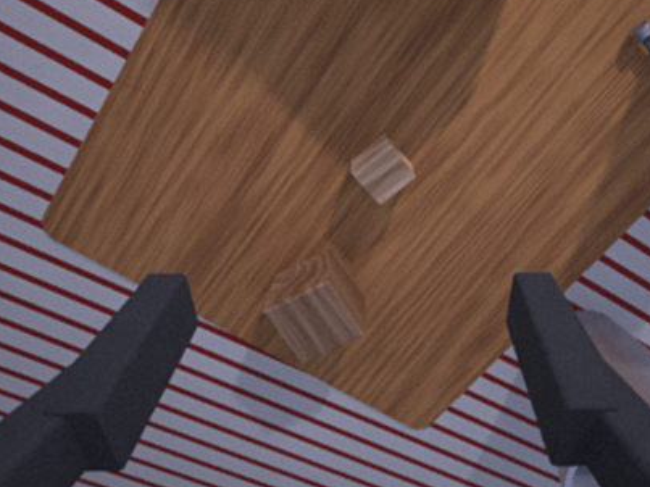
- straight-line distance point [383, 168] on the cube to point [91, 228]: 14.9 centimeters
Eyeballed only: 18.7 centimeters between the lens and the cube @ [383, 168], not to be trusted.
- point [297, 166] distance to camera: 22.3 centimeters
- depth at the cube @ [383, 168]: 19.8 centimeters
